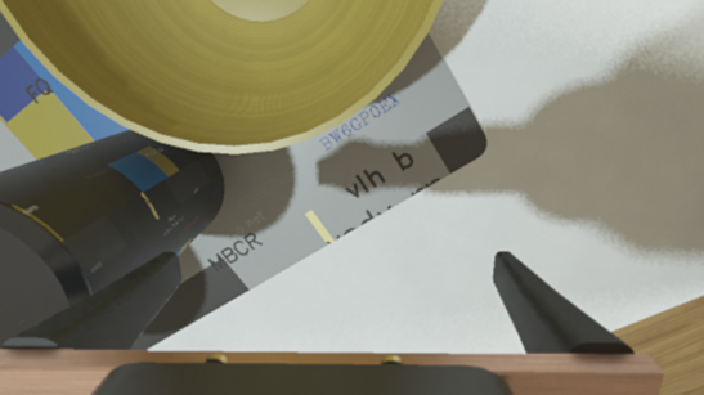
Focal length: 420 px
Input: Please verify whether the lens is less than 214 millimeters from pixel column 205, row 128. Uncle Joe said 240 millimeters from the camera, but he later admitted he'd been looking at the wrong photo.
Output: Yes
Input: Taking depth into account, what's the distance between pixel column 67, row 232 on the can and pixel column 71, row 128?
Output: About 138 millimeters
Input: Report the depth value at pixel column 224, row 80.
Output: About 199 millimeters
